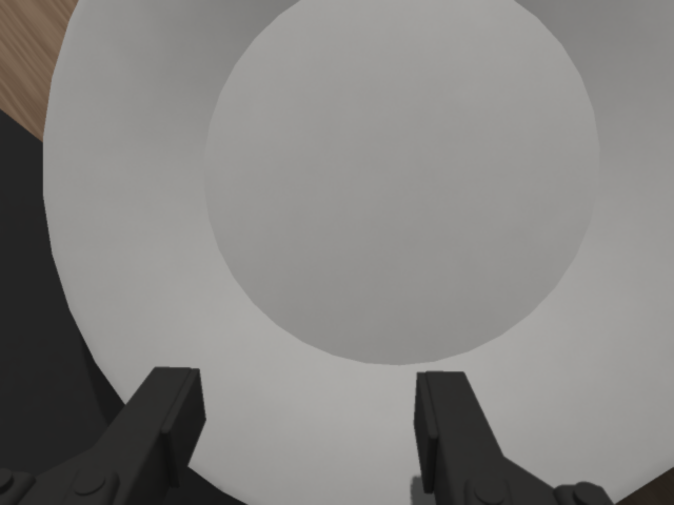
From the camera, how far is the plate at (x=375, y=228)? 0.14 m
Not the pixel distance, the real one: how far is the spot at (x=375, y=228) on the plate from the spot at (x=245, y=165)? 0.043 m
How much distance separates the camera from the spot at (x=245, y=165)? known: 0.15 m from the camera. 0.15 m
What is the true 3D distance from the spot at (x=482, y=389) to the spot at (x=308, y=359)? 0.049 m
